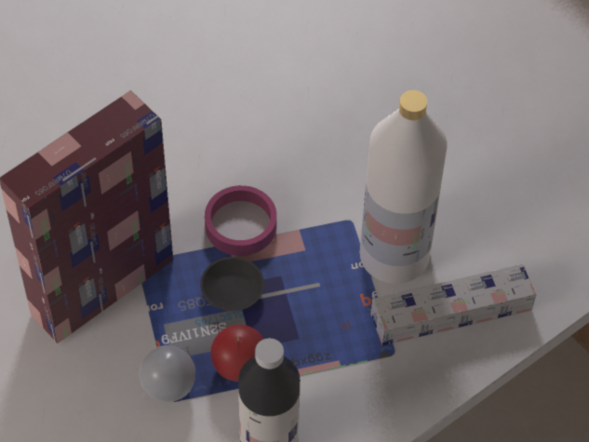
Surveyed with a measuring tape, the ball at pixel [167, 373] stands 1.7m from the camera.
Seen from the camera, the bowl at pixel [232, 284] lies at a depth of 1.8m.
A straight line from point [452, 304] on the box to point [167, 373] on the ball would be 0.3m long.
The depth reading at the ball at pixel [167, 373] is 1.7m.
